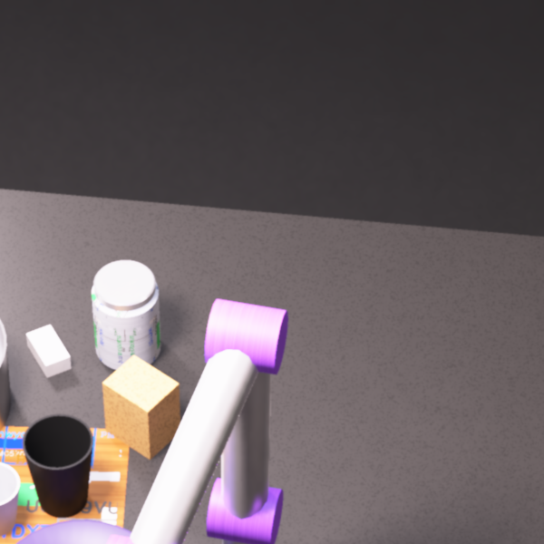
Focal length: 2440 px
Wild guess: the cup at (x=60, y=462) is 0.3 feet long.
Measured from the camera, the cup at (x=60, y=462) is 10 feet away.
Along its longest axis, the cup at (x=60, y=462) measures 0.4 feet.
